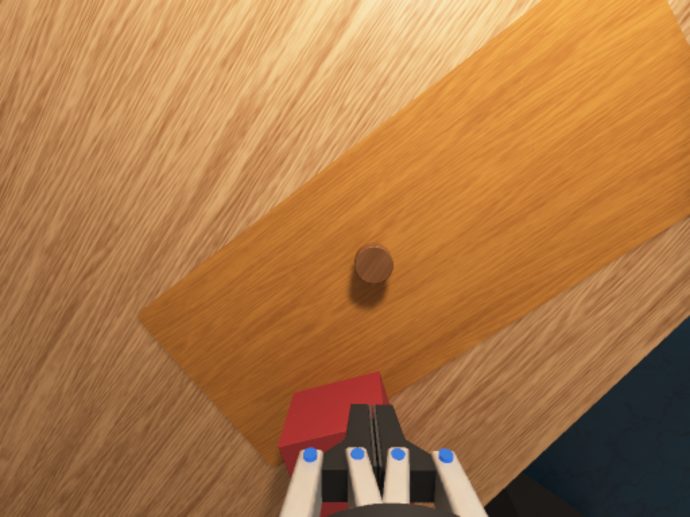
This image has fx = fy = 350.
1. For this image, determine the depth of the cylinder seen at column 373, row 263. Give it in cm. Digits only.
33.1
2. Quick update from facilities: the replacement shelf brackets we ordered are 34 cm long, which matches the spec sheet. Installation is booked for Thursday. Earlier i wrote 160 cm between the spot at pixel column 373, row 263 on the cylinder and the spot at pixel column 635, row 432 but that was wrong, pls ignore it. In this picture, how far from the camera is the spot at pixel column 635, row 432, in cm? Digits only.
122.1
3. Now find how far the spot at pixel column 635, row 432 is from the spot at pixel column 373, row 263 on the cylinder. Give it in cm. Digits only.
146.8
